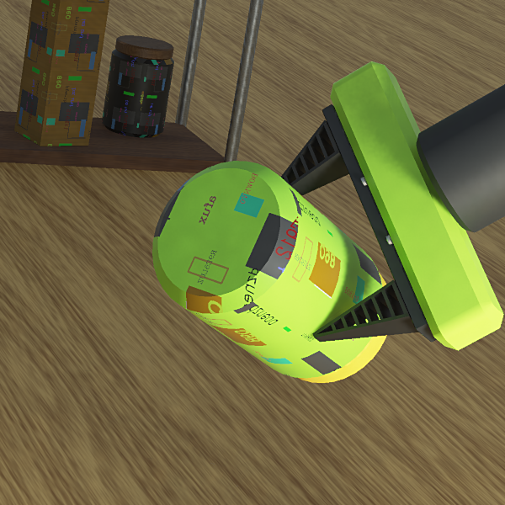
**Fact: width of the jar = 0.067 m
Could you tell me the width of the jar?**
You said it's 0.067 m.

